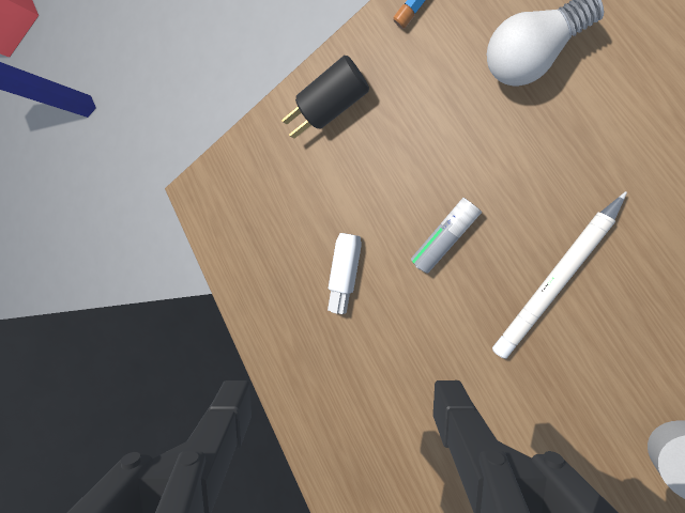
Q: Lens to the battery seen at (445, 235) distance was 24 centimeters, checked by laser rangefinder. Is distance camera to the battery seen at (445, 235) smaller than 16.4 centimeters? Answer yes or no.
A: No
